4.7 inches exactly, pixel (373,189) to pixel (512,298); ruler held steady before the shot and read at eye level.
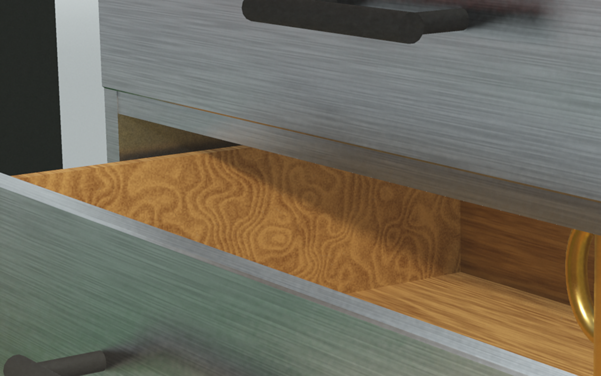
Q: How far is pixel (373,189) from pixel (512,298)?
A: 4.7 inches
